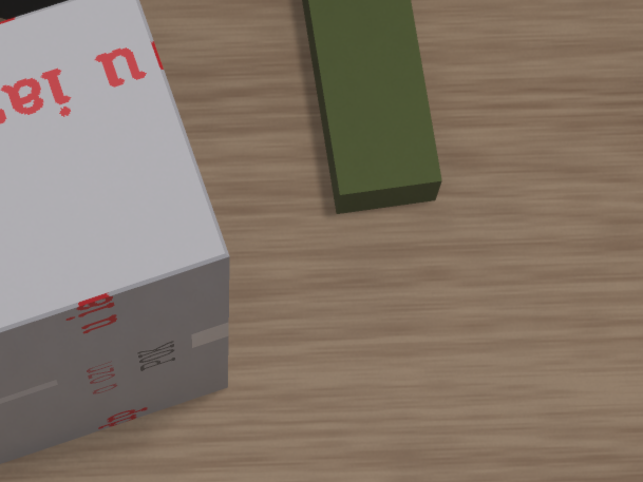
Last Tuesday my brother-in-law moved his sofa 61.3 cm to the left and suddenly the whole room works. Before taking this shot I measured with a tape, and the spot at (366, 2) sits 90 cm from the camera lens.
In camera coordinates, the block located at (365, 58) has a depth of 89.5 cm.
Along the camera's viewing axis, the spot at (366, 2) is 90 cm out.
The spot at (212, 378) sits 86.1 cm from the camera.
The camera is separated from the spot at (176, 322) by 75 cm.
